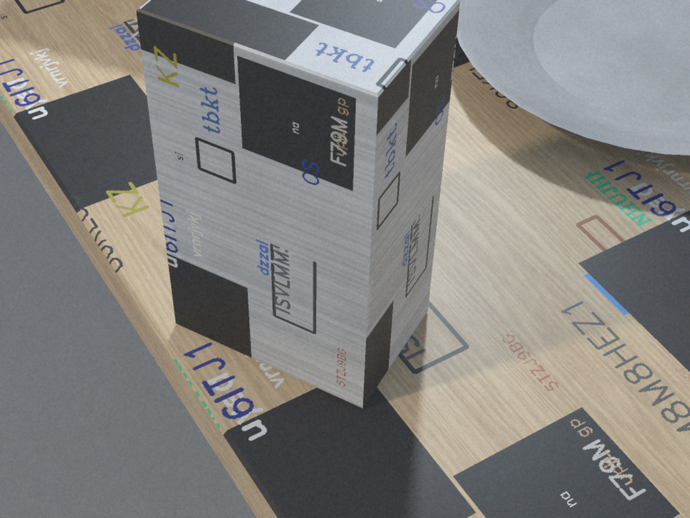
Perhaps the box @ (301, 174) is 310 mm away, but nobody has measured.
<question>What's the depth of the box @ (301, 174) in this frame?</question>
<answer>430 mm</answer>
